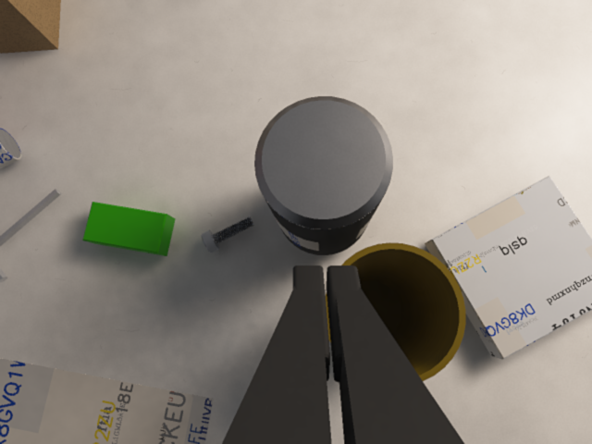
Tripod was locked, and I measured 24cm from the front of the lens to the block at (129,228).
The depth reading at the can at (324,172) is 16cm.
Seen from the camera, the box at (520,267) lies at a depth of 22cm.
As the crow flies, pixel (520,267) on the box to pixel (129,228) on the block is 19cm.
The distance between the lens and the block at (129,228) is 24cm.
